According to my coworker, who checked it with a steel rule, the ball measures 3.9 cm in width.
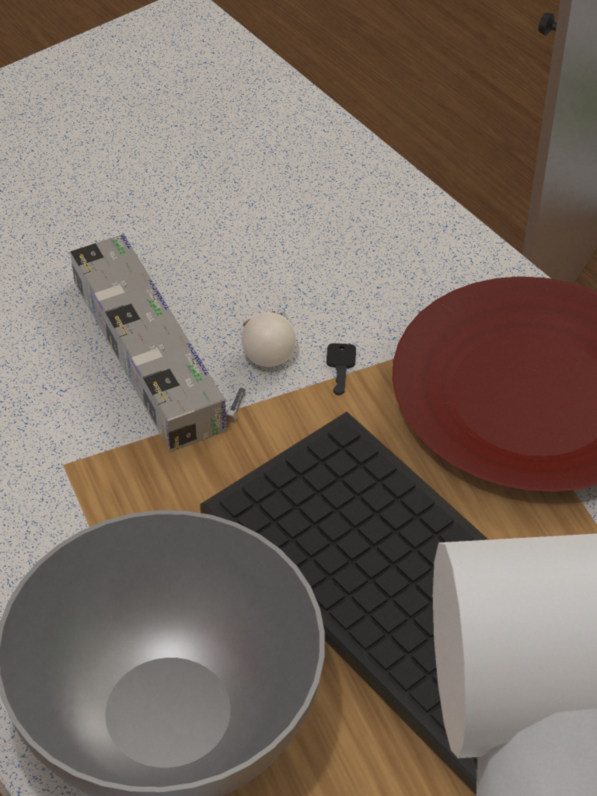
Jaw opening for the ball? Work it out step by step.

Real span = 3.9 cm (as stated)
So the width is 3.9 cm.
